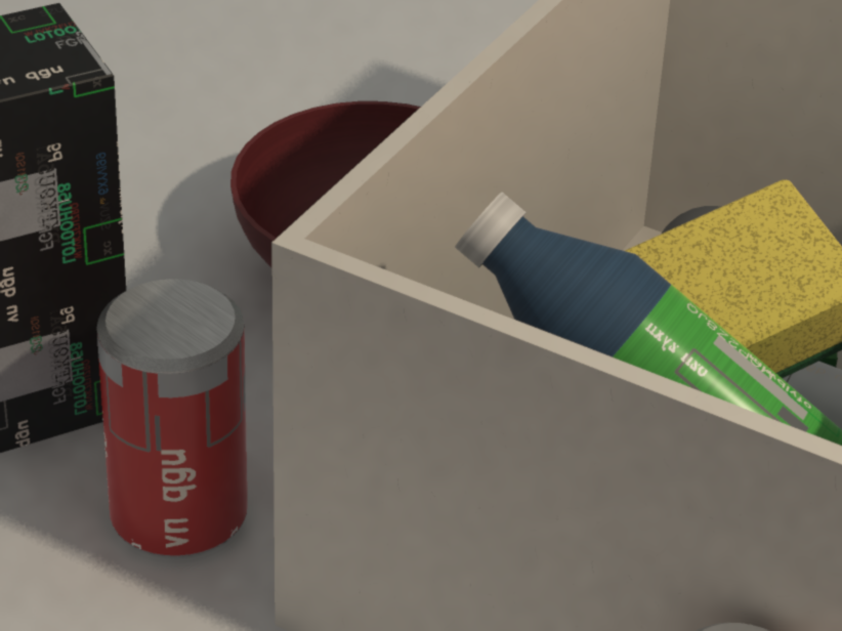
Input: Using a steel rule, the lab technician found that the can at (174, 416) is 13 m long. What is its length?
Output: I think there's been a mix-up: it looks like 13.3 centimeters, not 13 m.
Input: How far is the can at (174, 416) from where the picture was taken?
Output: 100.7 centimeters
